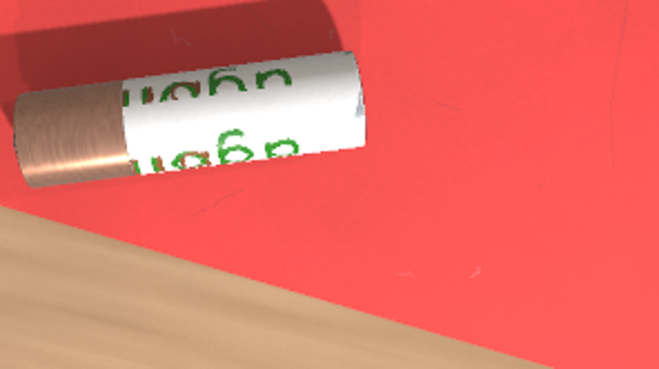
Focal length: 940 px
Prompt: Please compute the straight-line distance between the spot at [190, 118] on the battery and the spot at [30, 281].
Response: 44 mm

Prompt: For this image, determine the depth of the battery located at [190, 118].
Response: 131 mm

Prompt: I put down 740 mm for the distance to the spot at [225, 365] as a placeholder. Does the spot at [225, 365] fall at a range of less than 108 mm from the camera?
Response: nope

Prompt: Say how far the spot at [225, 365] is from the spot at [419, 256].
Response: 37 mm

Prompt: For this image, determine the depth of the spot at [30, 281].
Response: 153 mm

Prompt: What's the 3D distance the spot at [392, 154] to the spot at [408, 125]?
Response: 5 mm

